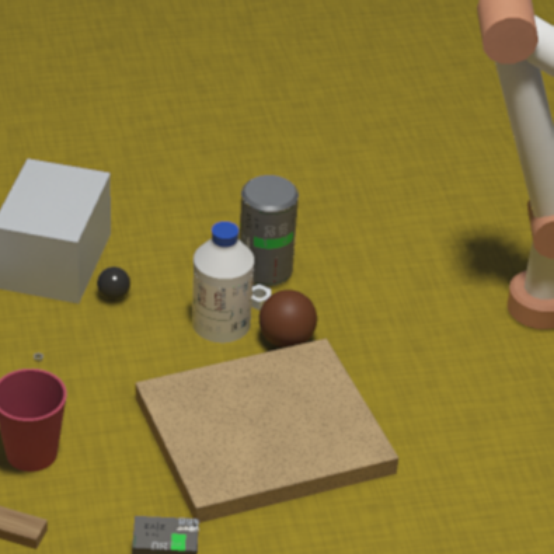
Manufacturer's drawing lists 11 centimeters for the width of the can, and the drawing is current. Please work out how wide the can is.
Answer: You said it's 11 centimeters.
